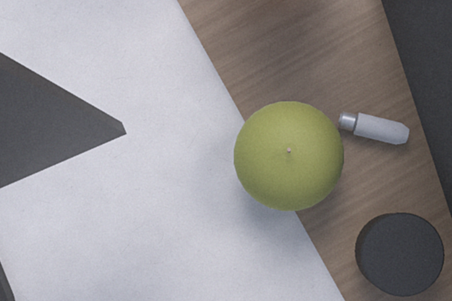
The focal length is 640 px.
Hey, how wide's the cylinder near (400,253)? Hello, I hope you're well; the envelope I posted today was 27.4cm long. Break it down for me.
Distance from the camera ≈ 46.8 cm
Opposite edges: (368, 221), (432, 284)
Size in pixels = √((432 − 368)² + (284 − 221)²) = 90 px
Real size = distance from the camera × size in pixels ÷ focal length = 46.8 × 90 ÷ 640 = 6.6 cm
